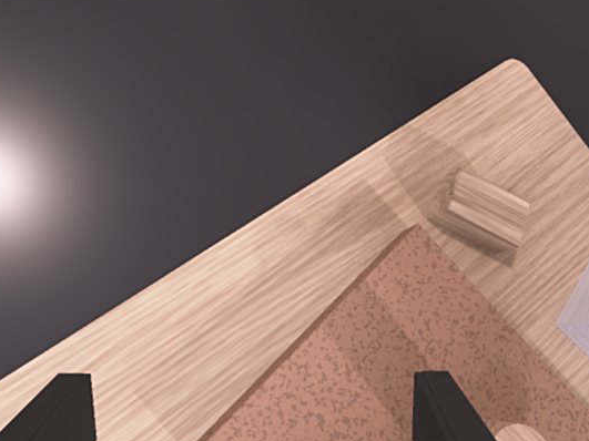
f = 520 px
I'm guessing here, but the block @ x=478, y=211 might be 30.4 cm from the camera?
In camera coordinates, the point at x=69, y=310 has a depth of 32.3 cm.
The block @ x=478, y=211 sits 39 cm from the camera.
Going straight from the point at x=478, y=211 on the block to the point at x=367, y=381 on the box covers 15.2 cm.
